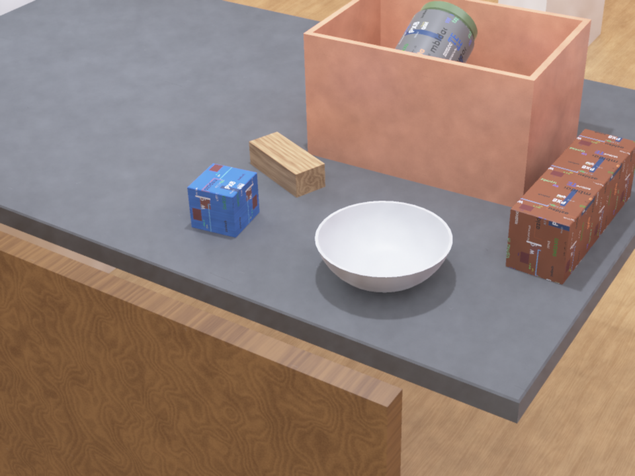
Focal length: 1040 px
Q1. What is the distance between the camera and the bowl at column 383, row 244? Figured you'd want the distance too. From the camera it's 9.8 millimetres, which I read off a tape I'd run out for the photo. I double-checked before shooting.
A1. Roughly 1186 millimetres. The 9.8 millimetres figure must have the wrong number or unit.

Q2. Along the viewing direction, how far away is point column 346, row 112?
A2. Its depth is about 1318 millimetres.

